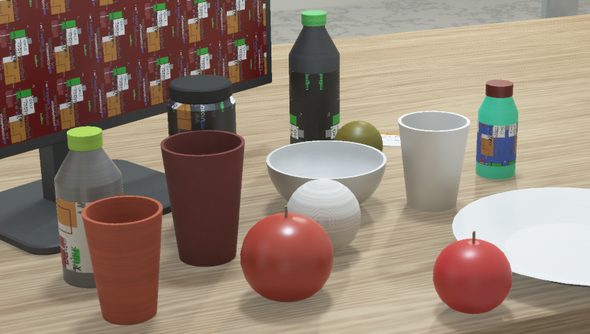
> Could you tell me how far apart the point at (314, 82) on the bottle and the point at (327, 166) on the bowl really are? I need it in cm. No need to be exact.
about 14 centimeters
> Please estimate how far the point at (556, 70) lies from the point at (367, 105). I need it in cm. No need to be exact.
about 35 centimeters
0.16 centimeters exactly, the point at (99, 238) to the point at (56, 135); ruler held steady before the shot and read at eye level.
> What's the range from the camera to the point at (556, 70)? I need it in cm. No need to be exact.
about 165 centimeters
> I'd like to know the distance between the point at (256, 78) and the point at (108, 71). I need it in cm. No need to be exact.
about 22 centimeters
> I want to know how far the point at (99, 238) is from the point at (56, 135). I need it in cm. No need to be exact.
About 27 centimeters, going by the photo. Is 0.16 centimeters a typo?
